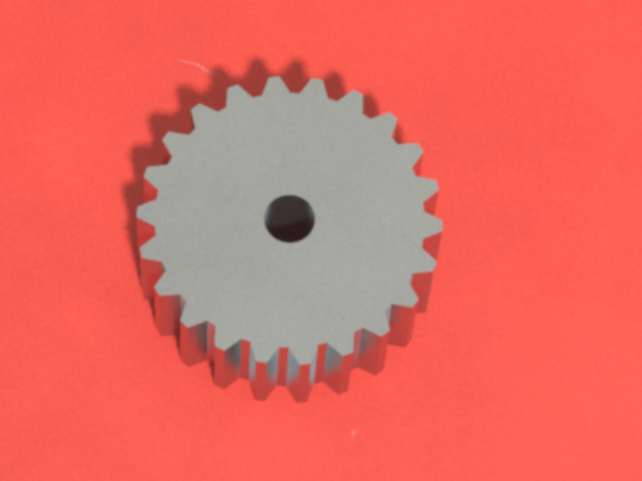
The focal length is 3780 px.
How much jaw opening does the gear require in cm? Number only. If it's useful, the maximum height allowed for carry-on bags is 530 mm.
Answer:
5.2
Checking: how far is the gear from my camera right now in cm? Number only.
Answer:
64.6
